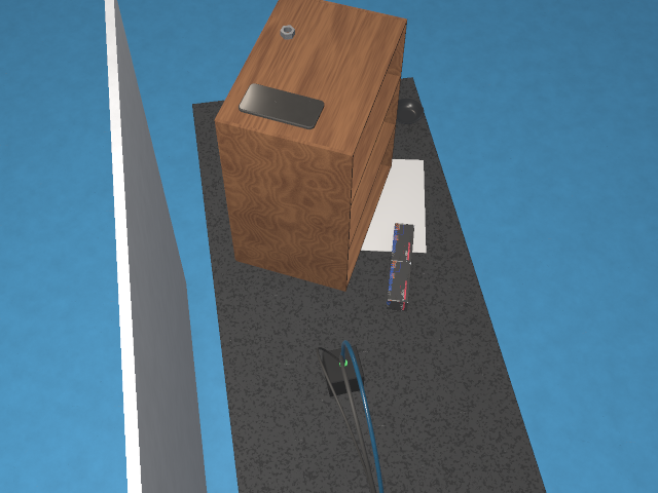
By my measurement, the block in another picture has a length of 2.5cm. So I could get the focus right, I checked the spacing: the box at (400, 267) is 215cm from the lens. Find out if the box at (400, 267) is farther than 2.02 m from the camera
yes
